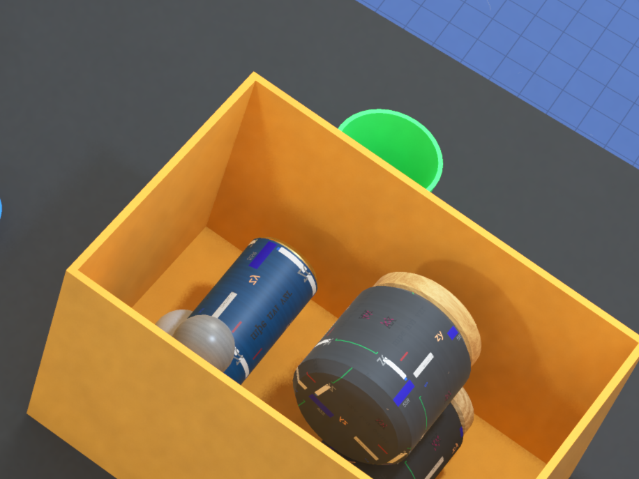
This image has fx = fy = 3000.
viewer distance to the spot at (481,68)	3 metres
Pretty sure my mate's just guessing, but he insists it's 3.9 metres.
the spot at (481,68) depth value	3 metres
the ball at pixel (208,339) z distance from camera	1.8 metres
